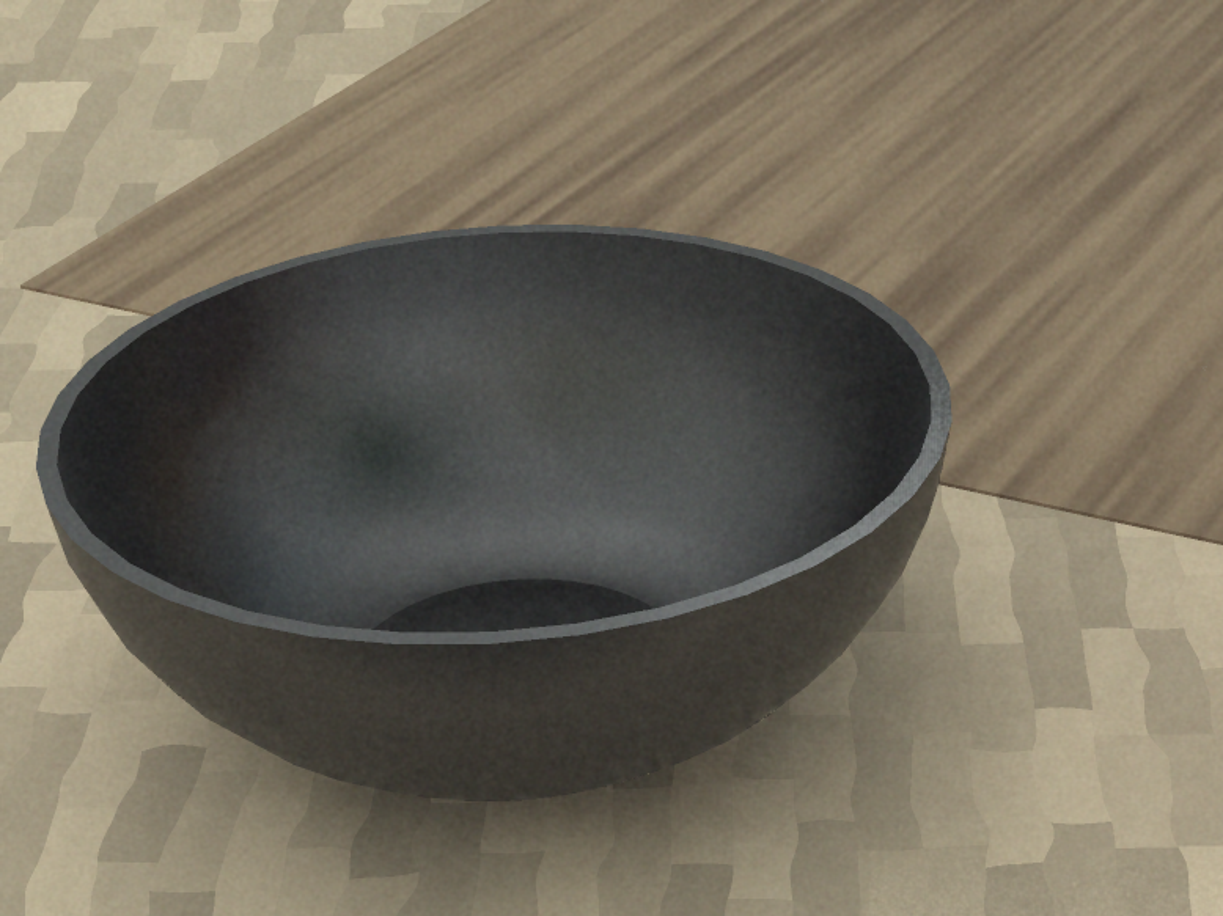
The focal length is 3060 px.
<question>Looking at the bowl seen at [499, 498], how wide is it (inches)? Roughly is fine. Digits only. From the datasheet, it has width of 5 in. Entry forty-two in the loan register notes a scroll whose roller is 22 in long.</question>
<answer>5</answer>
